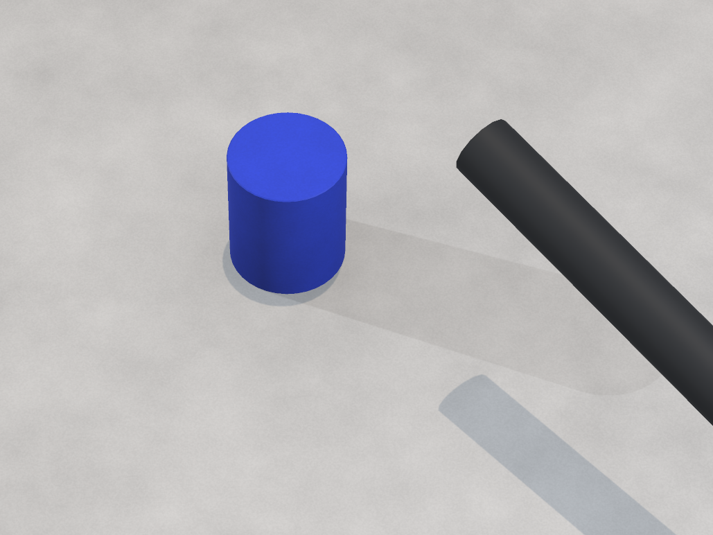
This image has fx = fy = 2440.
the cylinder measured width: 4.2 cm
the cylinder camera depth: 85.8 cm
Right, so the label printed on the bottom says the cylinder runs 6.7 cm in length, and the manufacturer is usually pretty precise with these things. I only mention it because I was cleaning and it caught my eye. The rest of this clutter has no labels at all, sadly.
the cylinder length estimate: 6.7 cm
